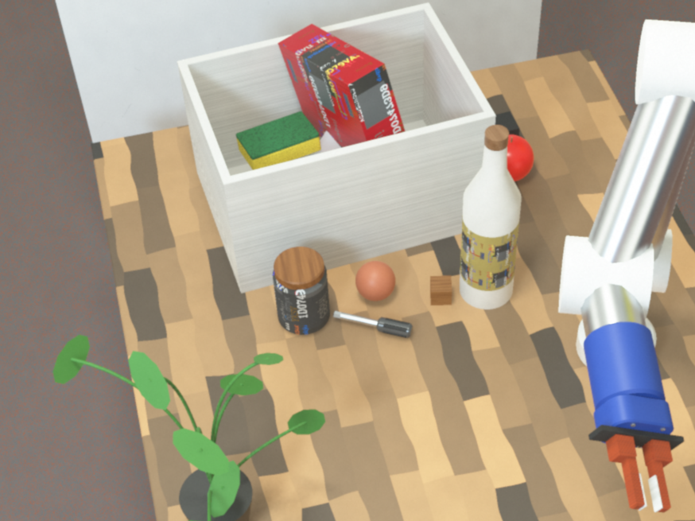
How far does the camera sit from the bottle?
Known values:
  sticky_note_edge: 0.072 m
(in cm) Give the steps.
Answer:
True size ≈ 7.4 cm
Edges: (462, 214), (519, 219)
Size in pixels = sqrt((519 - 462)^2 + (219 - 214)^2) = 57 px
Focal length ≈ 1290 px
Distance from the camera = focal length * true size / size in pixels = 1290 * 7.4 / 57 = 167.5 cm
